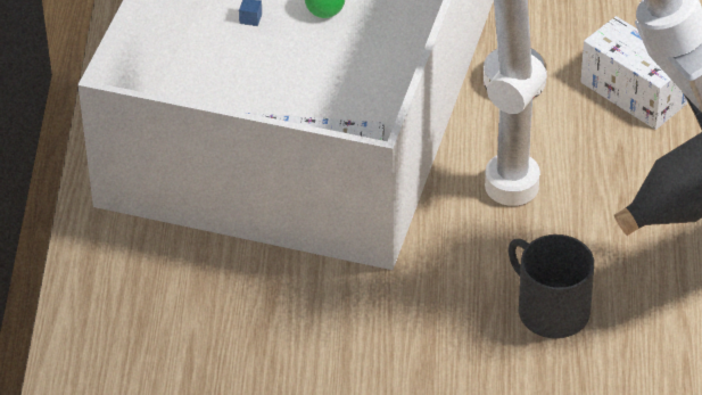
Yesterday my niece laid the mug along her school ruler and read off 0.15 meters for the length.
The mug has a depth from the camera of 3.65 meters.
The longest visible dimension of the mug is 0.15 meters.
